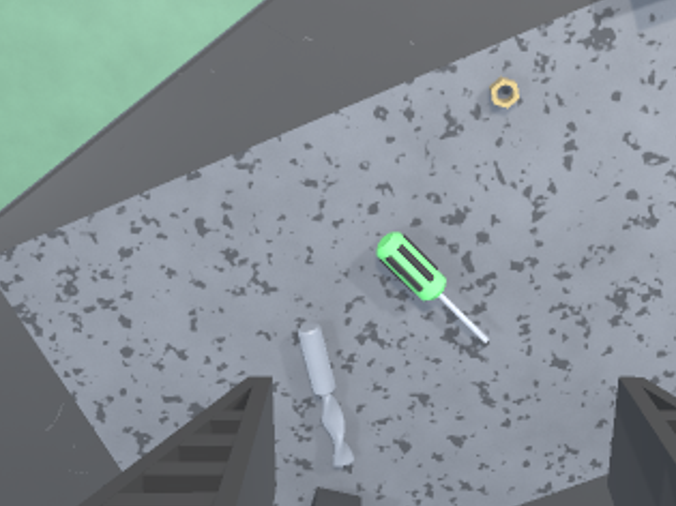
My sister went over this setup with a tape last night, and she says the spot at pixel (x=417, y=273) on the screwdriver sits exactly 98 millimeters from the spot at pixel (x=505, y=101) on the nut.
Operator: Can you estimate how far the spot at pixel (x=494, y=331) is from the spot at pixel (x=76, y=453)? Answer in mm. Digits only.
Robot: 251
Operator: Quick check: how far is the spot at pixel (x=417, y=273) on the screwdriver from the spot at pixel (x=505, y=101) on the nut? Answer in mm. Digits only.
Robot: 98
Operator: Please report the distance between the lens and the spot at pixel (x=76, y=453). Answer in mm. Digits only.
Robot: 507
